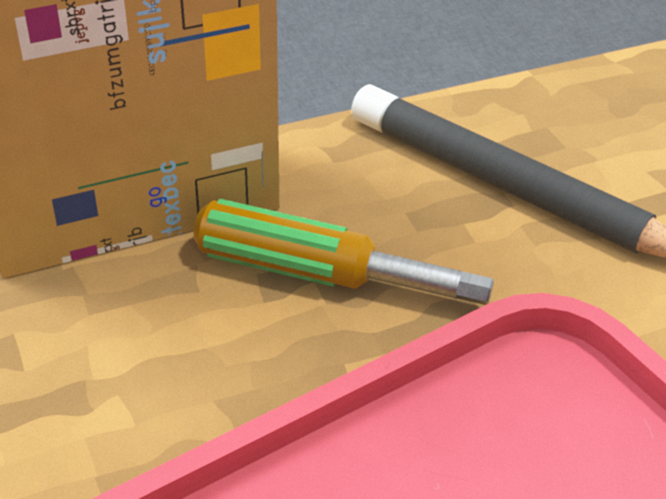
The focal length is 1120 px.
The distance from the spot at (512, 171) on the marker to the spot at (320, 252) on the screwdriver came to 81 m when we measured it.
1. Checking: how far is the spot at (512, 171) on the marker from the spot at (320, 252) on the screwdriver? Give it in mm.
That 81 m doesn't fit this picture. I'd estimate 81 mm.
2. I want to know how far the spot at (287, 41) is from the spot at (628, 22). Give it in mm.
605 mm.
